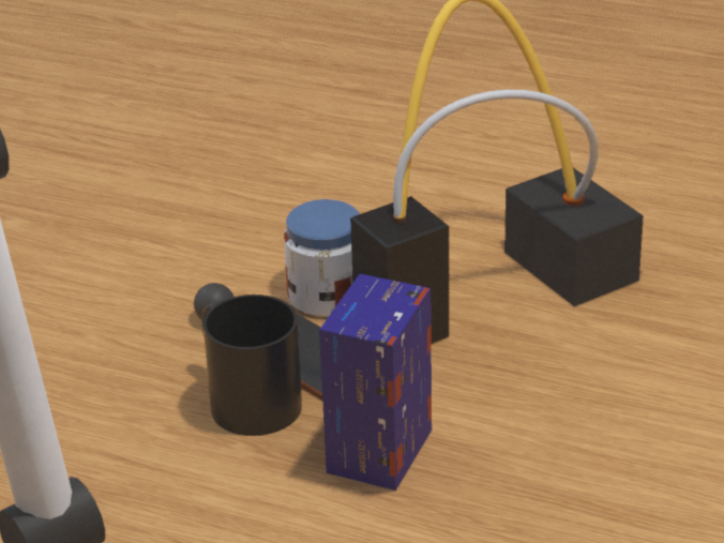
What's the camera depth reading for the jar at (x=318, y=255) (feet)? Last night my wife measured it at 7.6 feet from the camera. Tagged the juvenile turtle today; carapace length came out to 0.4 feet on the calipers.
7.6 feet
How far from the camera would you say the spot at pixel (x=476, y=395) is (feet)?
7.3 feet
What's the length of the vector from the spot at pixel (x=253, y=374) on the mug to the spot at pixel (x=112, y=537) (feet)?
0.8 feet
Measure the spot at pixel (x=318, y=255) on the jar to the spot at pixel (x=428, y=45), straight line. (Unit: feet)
1 foot
